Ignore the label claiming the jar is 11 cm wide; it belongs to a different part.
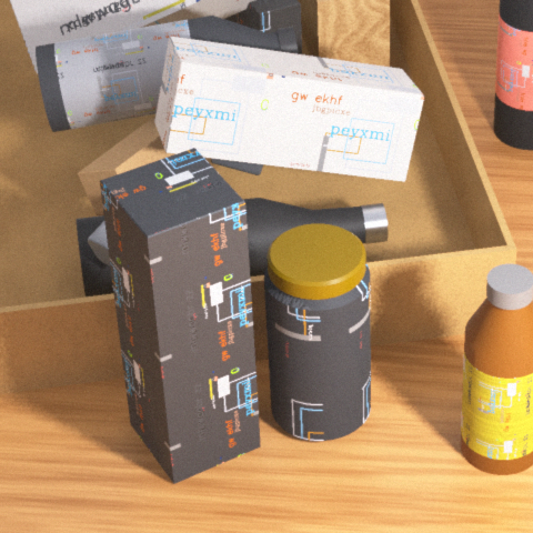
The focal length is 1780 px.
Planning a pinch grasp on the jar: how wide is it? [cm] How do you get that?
Depth ≈ 118.1 cm
Edges: (267, 333), (370, 330)
Apparent size = sqrt((370 - 267)^2 + (333 - 330)^2) = 103 px
True size = depth * apparent size / focal length = 118.1 * 103 / 1780 = 6.8 cm
